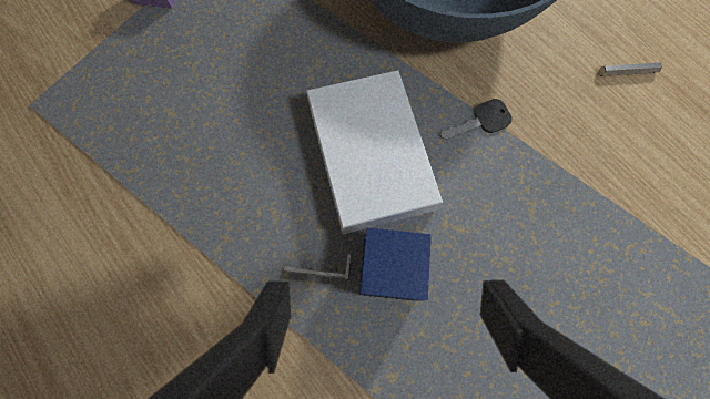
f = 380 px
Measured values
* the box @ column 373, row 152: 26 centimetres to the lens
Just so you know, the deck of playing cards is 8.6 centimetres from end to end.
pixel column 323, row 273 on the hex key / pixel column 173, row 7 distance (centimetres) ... 25.4
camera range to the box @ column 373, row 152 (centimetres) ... 26
